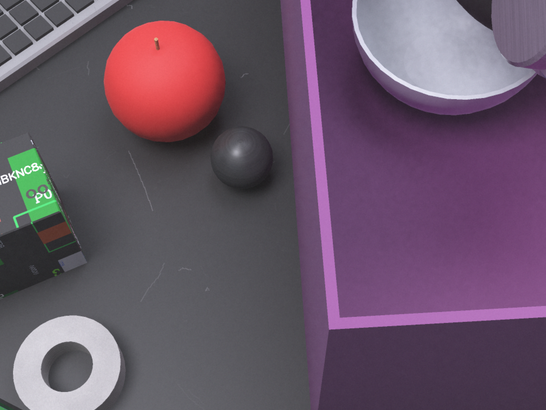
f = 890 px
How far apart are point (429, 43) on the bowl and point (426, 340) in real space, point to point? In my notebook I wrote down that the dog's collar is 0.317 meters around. 0.352 meters
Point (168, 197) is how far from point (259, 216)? 0.065 meters
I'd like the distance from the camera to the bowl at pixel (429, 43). 0.665 meters
